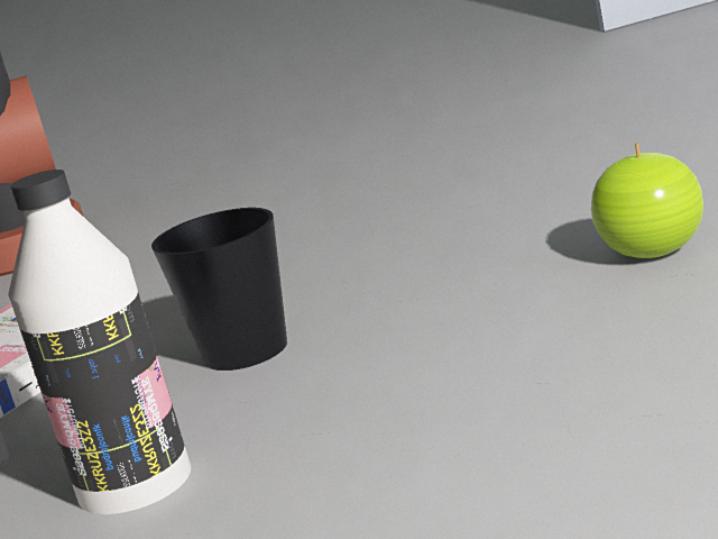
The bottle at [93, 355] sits 735 millimeters from the camera.
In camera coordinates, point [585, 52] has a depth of 1610 millimeters.
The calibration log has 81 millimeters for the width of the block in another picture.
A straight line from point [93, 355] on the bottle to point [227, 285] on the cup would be 175 millimeters long.
